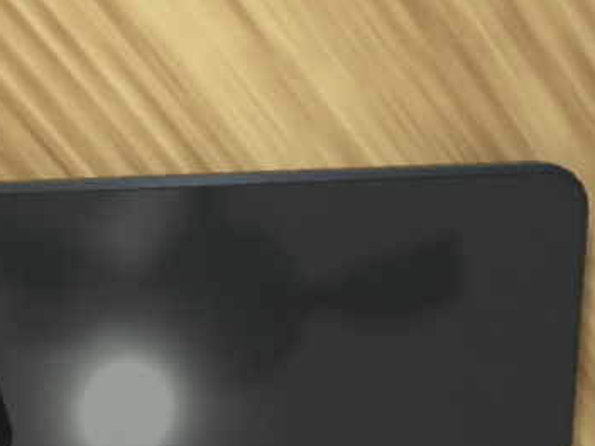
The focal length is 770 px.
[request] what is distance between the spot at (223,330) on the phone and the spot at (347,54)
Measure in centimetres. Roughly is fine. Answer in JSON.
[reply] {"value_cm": 6}
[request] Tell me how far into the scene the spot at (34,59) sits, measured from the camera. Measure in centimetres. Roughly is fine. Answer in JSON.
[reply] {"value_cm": 15}
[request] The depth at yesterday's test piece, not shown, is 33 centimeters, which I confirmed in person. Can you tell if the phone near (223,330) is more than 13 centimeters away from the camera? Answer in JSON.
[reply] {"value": true}
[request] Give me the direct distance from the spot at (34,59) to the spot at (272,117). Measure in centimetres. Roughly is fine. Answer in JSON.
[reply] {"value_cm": 5}
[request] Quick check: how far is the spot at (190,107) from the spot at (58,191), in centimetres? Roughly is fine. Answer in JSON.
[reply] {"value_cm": 3}
